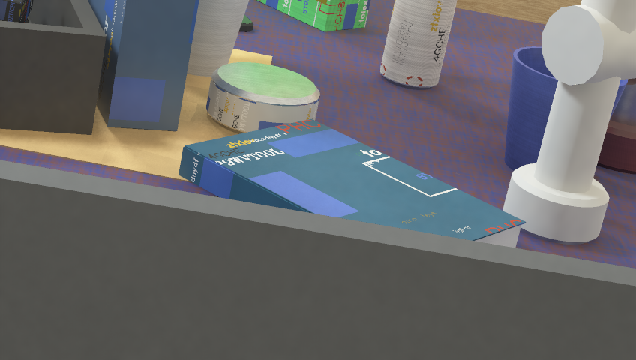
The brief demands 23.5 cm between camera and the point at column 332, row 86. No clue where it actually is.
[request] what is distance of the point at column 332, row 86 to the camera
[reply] Depth: 132.1 cm.
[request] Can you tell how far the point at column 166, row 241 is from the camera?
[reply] Roughly 67.5 cm.
